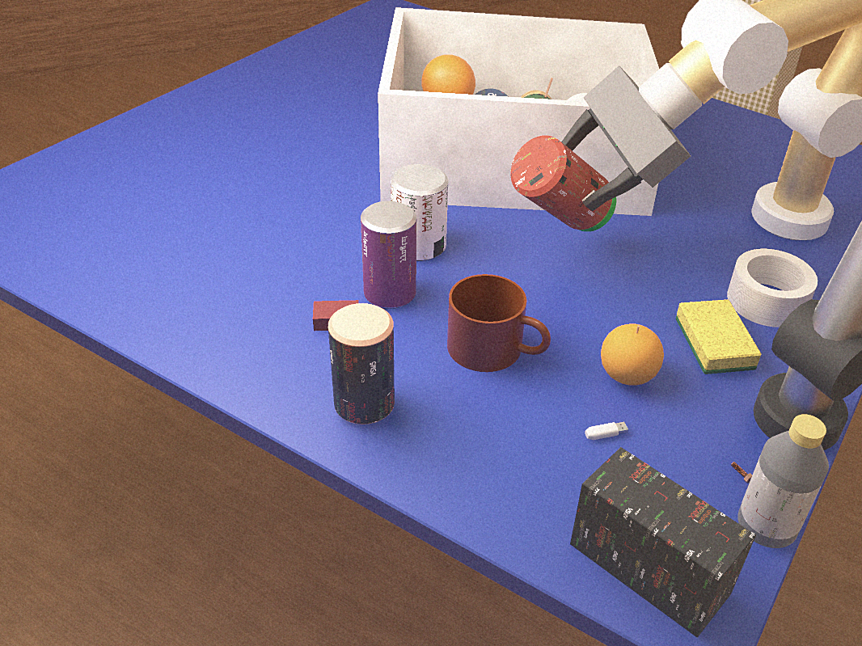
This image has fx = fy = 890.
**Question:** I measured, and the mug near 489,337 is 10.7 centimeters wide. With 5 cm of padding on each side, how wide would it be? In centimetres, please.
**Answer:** 20.7

